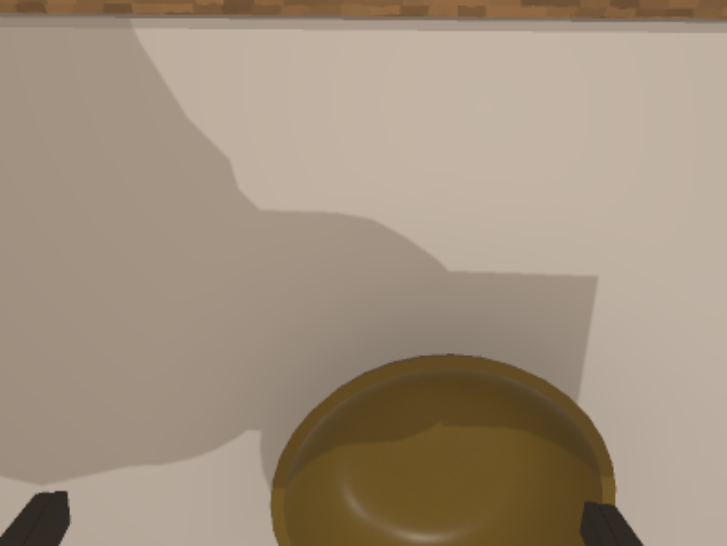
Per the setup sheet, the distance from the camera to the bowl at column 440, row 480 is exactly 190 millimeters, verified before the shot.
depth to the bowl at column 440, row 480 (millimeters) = 190
